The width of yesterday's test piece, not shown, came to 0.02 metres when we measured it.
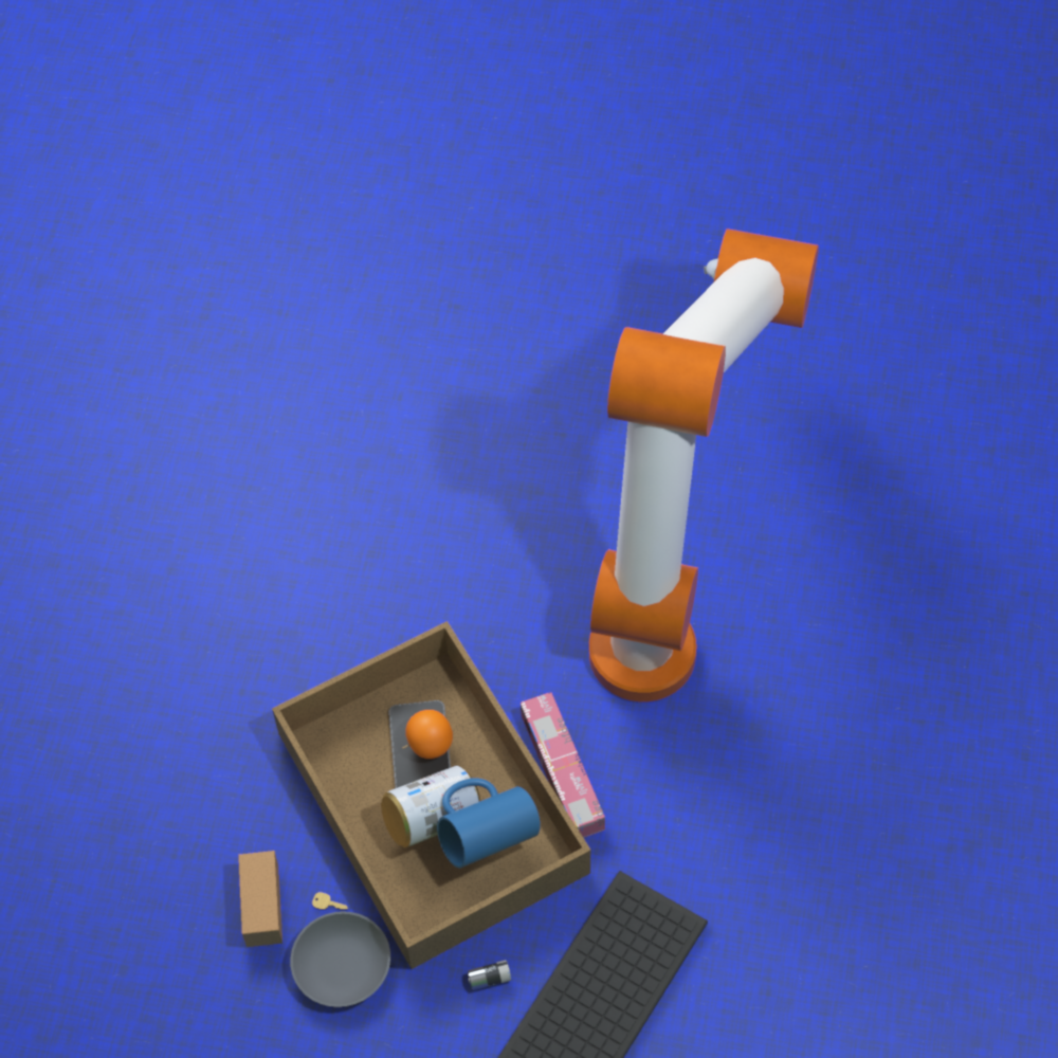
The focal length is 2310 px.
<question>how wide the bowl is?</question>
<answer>0.12 metres</answer>
